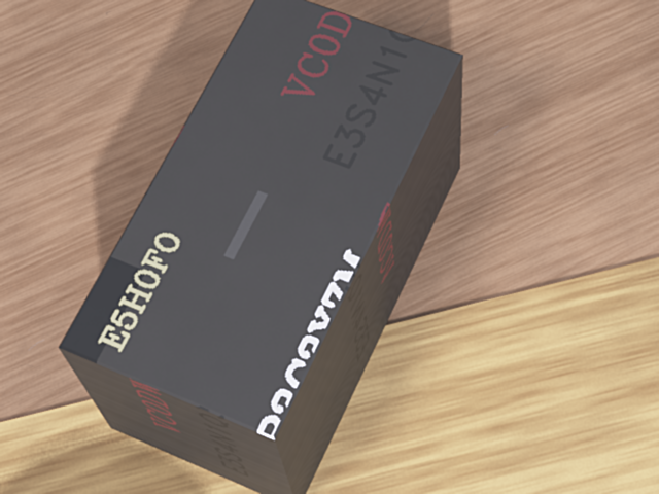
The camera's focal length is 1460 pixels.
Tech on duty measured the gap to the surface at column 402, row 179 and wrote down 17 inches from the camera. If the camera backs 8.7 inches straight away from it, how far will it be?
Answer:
25.7 inches
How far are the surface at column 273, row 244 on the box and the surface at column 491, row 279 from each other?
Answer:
about 4.1 inches
